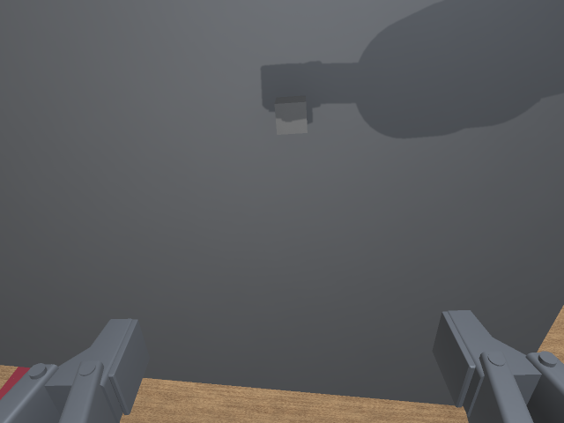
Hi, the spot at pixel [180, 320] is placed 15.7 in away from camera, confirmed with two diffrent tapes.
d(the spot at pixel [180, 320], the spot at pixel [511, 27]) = 15.1 in
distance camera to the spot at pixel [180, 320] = 15.7 in
